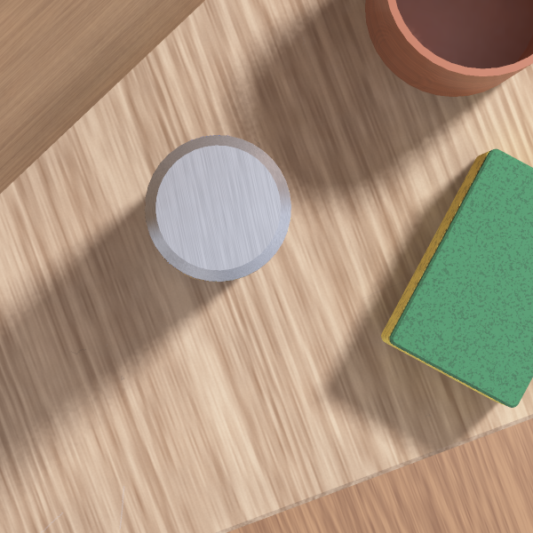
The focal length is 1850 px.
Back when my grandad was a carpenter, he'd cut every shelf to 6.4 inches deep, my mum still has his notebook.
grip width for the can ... 2.1 inches
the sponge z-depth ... 29.9 inches
